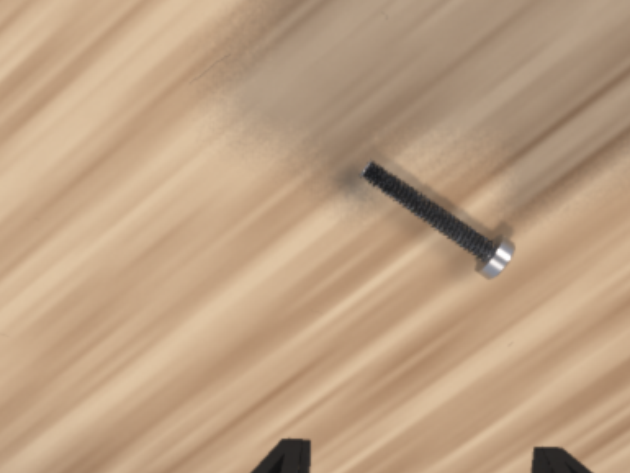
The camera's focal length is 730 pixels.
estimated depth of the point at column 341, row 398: 8 in
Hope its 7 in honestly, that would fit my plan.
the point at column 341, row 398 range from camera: 8 in
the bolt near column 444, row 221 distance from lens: 7 in
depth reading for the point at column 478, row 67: 7 in
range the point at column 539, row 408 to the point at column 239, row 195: 4 in
